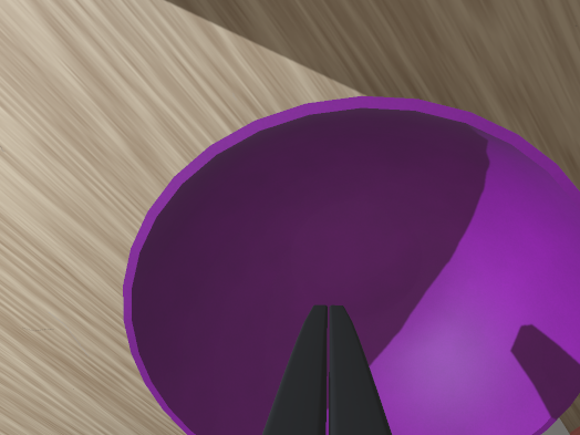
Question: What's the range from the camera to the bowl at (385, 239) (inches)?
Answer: 7.4in.

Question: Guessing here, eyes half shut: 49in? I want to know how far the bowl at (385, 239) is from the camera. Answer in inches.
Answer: 7.4in.

